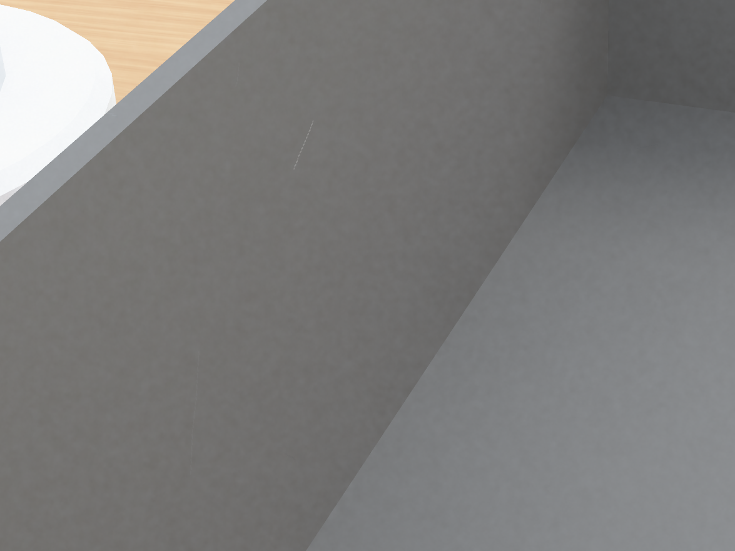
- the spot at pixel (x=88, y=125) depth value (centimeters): 44.3
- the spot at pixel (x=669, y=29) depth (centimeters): 48.2
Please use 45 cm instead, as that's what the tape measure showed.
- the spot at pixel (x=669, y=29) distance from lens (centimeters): 45
